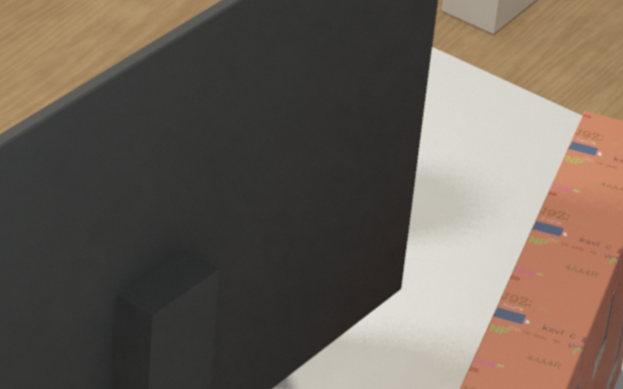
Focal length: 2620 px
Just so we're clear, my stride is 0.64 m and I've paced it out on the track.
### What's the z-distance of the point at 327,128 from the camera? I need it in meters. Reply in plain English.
Seen from the camera, the point at 327,128 lies at a depth of 1.52 m.

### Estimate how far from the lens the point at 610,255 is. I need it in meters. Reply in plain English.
Seen from the camera, the point at 610,255 lies at a depth of 1.59 m.

